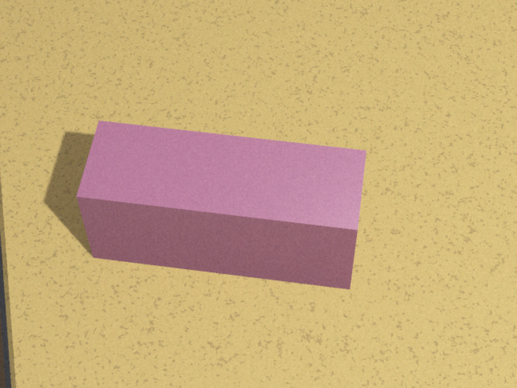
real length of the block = 96 millimeters
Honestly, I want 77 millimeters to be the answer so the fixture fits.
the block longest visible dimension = 96 millimeters
